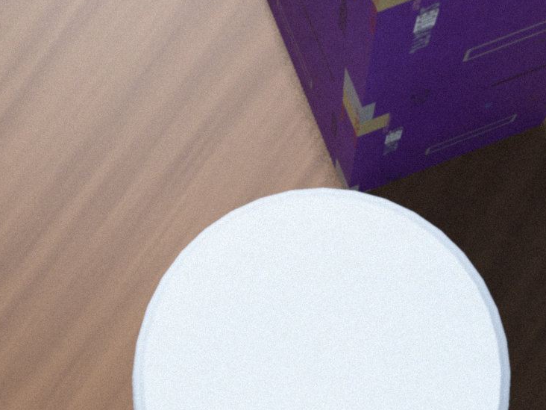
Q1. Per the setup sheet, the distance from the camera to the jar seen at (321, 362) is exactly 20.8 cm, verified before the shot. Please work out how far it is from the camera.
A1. 20.8 cm

